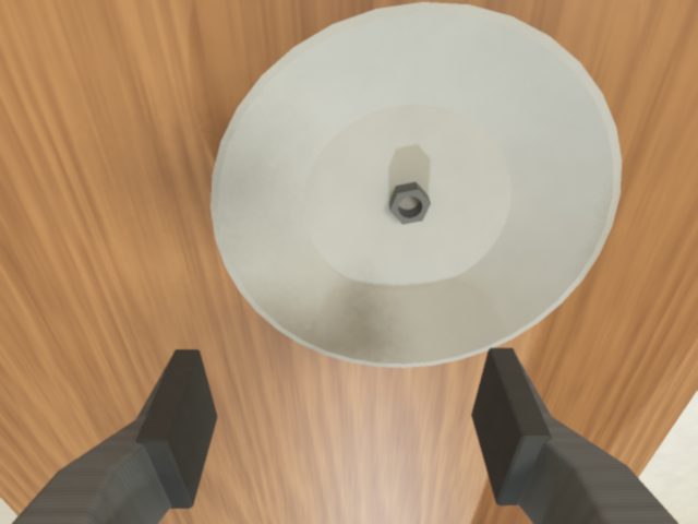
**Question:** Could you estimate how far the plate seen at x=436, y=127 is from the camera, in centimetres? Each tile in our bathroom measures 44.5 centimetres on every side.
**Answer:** 18.3 centimetres

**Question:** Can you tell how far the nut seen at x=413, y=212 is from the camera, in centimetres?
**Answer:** 20.1 centimetres

